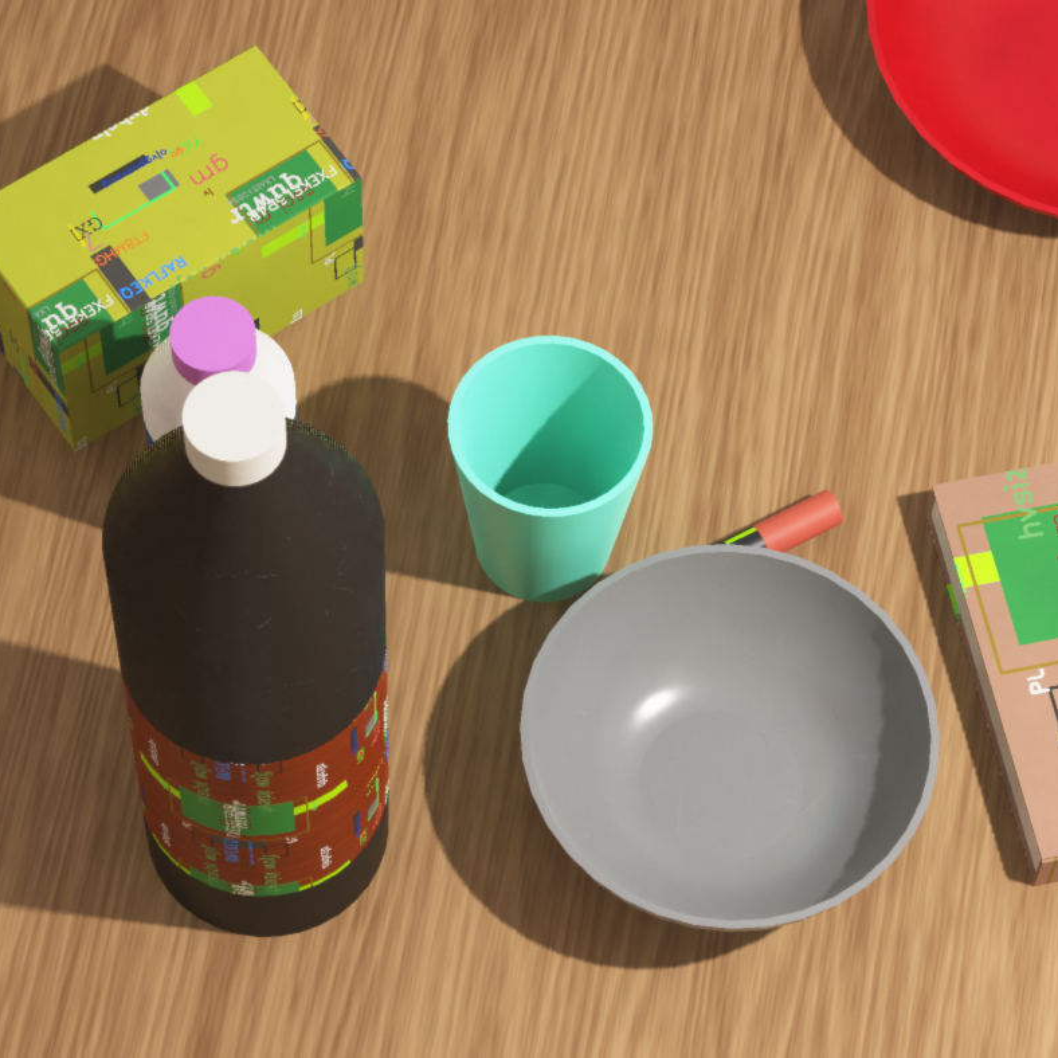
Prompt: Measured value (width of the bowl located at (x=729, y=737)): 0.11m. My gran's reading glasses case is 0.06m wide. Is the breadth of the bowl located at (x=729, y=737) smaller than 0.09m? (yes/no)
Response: no

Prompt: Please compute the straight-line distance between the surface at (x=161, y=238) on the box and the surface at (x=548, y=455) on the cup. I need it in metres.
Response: approx. 0.12m

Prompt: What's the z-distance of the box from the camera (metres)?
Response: approx. 1.12m

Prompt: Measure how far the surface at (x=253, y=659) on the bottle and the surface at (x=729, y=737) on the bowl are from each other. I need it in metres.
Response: approx. 0.22m

